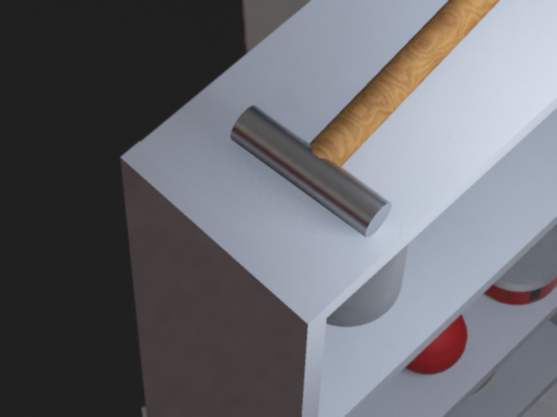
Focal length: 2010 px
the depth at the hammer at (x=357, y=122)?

4.2 feet.

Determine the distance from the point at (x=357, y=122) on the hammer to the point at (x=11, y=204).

5.4 feet.

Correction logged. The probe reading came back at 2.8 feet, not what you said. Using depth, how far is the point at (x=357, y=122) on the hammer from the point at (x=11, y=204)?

2.8 feet.

